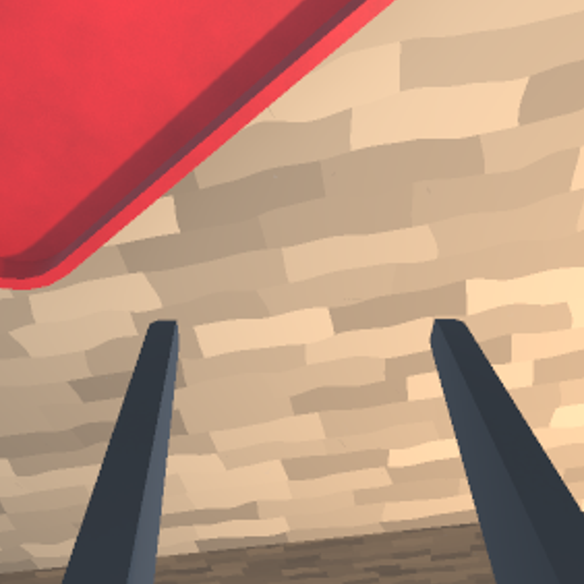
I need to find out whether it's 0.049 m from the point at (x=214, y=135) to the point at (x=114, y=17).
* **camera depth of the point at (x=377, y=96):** 0.234 m
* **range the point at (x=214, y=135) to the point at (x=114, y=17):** 0.056 m
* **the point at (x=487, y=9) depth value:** 0.216 m
